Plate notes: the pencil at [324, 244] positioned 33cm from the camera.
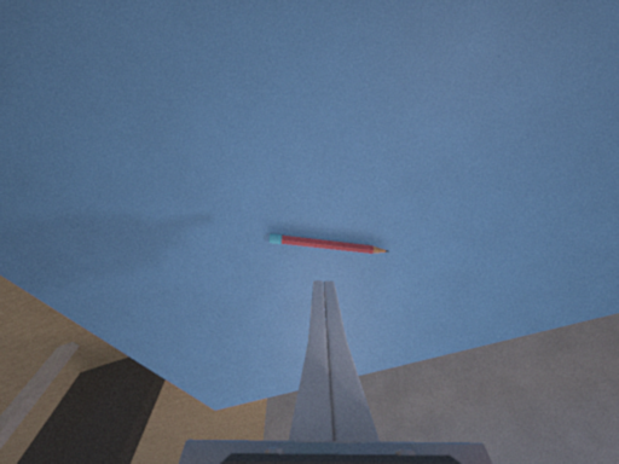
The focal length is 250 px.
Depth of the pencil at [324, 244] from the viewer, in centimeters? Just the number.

33

